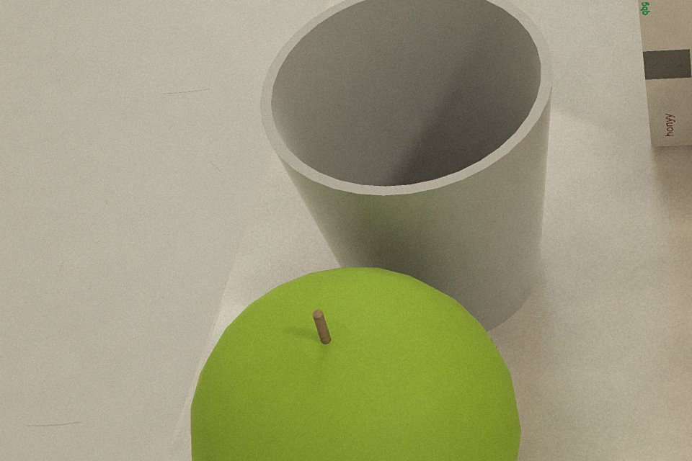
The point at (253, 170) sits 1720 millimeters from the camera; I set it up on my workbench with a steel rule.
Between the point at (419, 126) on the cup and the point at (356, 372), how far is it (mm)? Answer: 127 millimeters
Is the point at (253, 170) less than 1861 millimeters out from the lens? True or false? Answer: True
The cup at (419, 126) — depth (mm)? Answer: 547 millimeters
